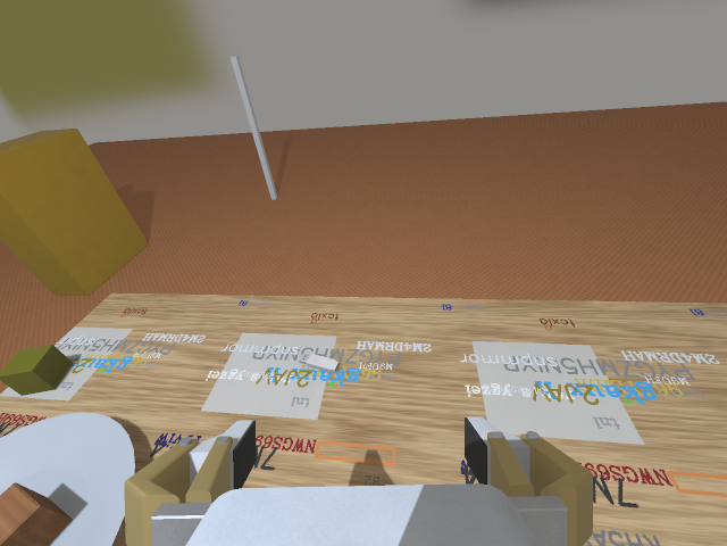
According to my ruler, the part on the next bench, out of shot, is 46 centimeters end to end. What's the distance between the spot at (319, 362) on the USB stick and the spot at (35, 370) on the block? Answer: approximately 35 centimeters
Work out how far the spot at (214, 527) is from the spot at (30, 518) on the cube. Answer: approximately 32 centimeters
